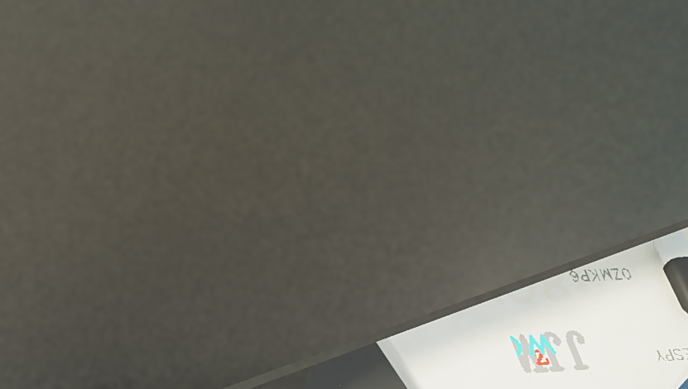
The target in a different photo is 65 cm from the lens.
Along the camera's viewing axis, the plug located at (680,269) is 115 cm out.
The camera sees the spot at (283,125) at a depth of 71 cm.
